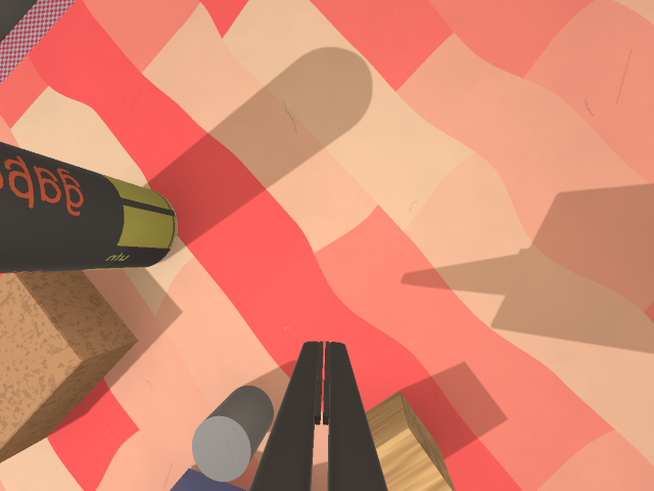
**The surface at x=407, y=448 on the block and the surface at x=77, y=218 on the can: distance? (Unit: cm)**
about 17.7 cm

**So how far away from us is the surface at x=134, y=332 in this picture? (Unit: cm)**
about 18.4 cm

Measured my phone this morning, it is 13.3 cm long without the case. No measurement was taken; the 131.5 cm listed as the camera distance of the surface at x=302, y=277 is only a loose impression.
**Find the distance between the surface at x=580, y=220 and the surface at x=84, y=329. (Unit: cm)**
about 28.9 cm

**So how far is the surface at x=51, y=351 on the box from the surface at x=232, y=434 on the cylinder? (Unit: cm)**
about 11.1 cm

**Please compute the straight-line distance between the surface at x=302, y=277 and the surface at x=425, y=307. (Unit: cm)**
about 7.5 cm

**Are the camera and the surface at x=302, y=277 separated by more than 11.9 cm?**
yes

